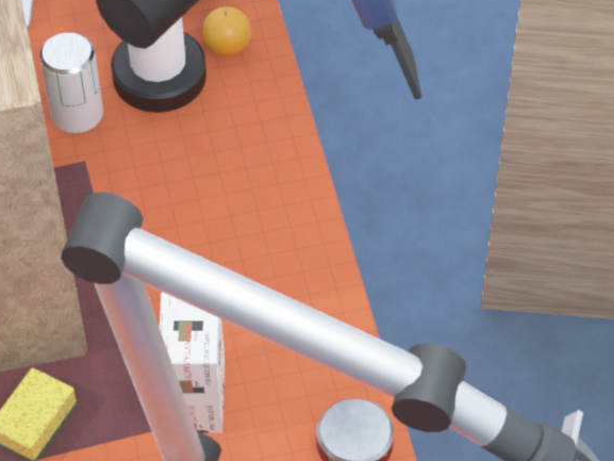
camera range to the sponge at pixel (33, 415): 2.06 m.
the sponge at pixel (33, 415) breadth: 0.06 m.
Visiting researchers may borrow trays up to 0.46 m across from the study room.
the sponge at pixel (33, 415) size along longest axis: 0.09 m.
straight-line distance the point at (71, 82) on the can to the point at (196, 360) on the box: 0.45 m.
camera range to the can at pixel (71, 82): 2.25 m.
